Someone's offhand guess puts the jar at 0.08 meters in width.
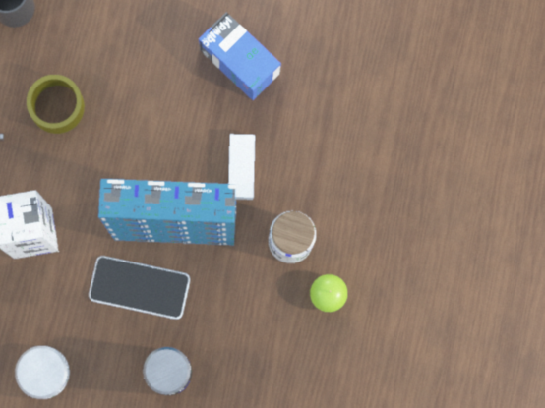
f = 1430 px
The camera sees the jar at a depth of 2.27 meters.
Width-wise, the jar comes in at 0.07 meters.
